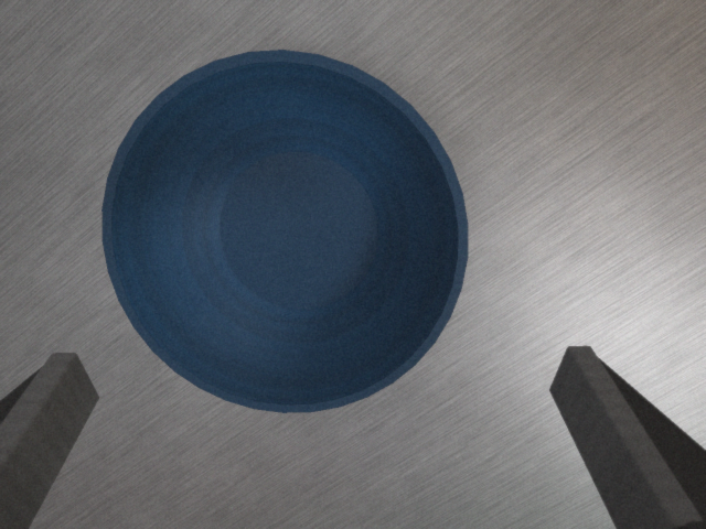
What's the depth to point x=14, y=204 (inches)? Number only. 6.5
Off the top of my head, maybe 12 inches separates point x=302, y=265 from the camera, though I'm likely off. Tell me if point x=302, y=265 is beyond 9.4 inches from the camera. no
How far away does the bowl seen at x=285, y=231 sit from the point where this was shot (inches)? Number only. 6.3
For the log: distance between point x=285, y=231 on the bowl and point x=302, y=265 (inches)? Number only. 0.5
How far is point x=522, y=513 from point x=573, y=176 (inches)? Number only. 5.7
